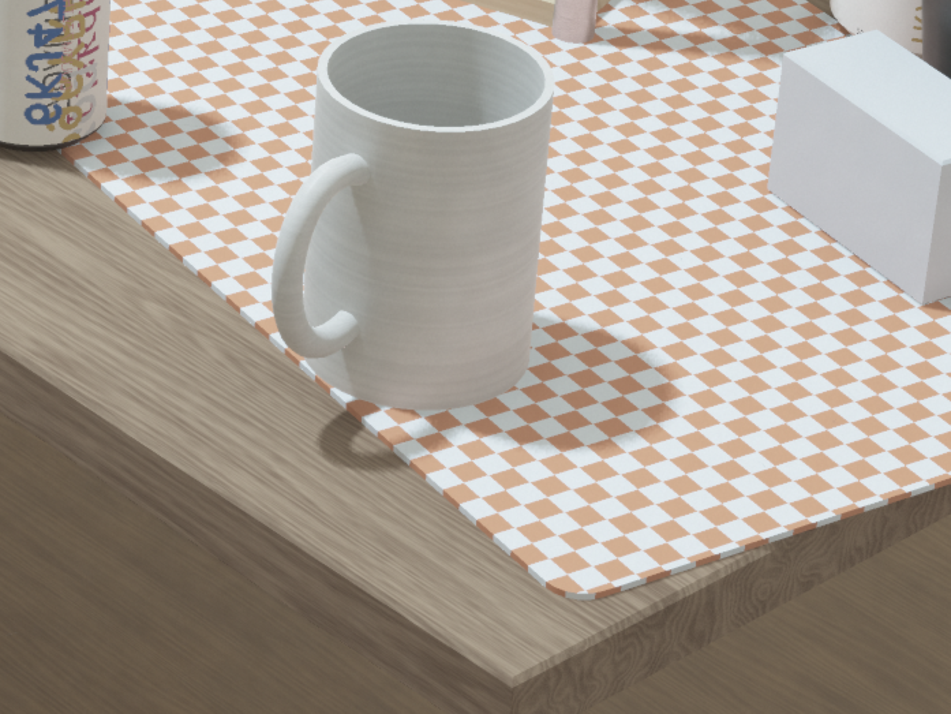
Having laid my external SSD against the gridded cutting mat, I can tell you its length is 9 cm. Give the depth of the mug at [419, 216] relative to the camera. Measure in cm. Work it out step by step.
Physical span ≈ 12.6 cm
Edge pixels: (392, 406), (427, 20)
Span in pixels = sqrt((427 - 392)^2 + (406 - 20)^2) = 388 px
Focal length ≈ 4340 px
Depth = focal length * physical span / span in pixels = 4340 * 12.6 / 388 = 140.9 cm
